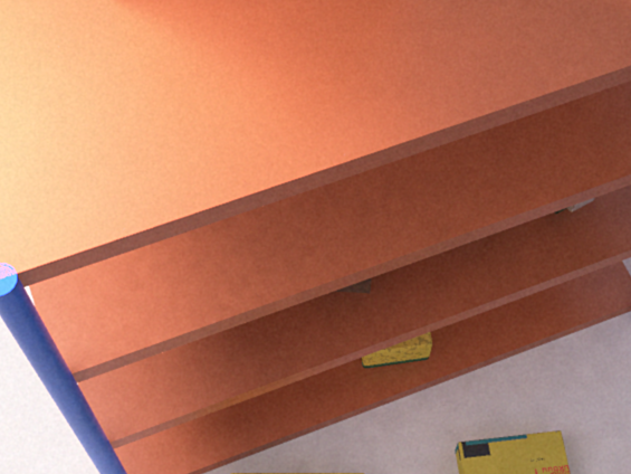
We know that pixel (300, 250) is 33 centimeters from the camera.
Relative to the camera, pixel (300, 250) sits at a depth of 33 centimeters.
